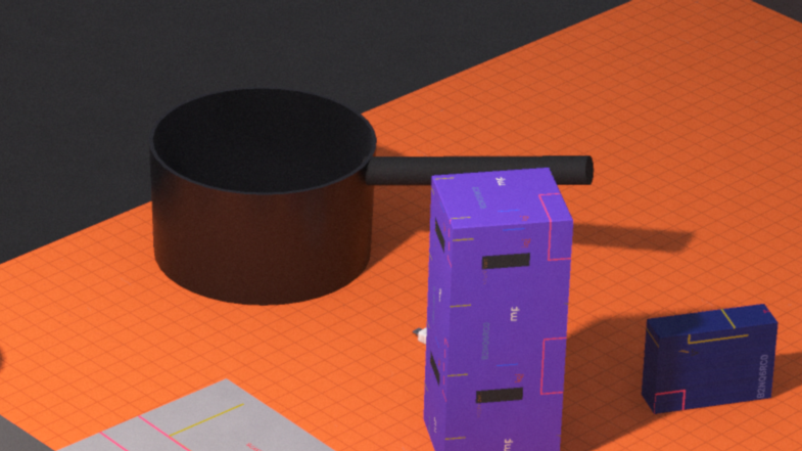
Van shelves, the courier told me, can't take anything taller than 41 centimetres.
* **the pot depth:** 259 centimetres
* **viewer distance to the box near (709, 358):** 249 centimetres
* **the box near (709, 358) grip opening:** 9 centimetres
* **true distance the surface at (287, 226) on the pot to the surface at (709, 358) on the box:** 33 centimetres
